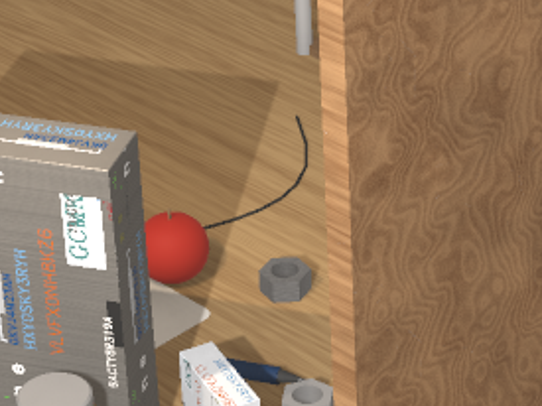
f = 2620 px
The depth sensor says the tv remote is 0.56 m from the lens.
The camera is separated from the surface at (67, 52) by 2.62 m.
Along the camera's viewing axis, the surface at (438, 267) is 1.61 m out.
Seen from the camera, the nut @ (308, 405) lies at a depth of 2.07 m.
